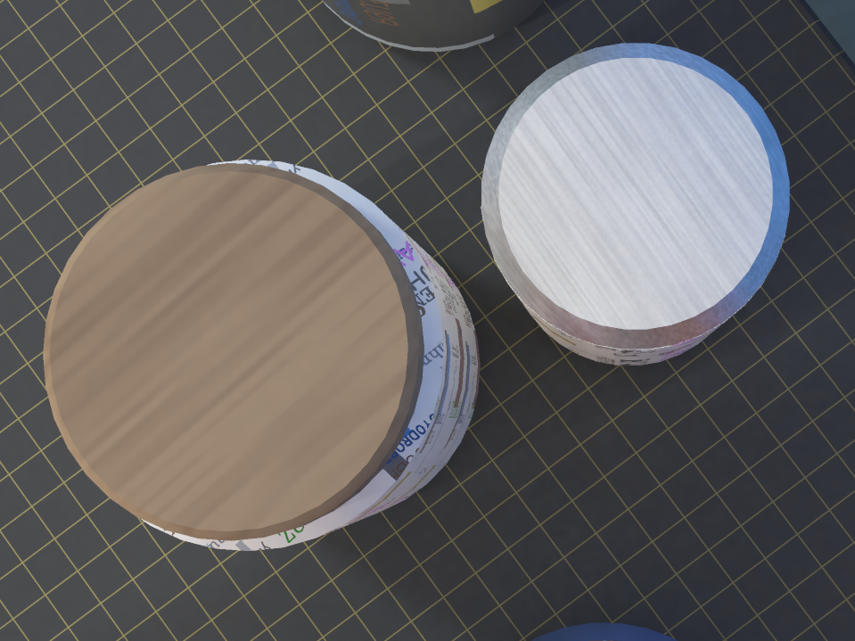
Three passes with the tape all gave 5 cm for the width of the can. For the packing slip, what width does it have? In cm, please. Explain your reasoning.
Real span ≈ 5.0 cm (from the question)
So the width is 5.0 cm.
